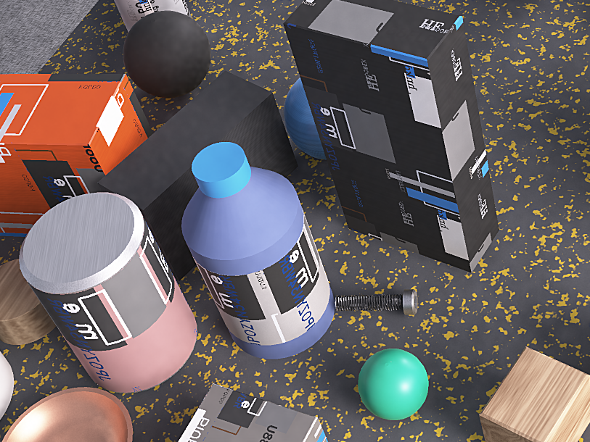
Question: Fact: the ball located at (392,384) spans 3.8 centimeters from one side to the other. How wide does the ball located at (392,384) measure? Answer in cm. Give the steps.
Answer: True size ~ 3.8 cm (as stated)
Answer: 3.8 cm
